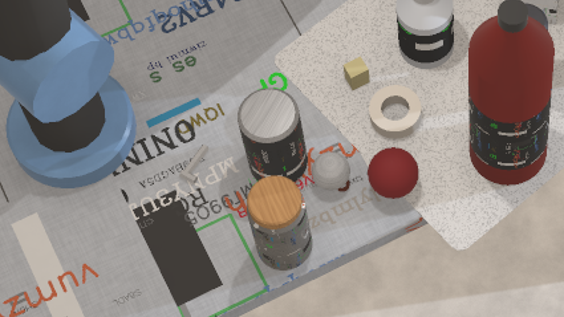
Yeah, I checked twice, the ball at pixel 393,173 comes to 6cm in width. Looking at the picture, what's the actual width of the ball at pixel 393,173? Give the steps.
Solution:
Physical size = 6.0 cm, as given
There's nothing to calculate: the width is 6.0 cm.
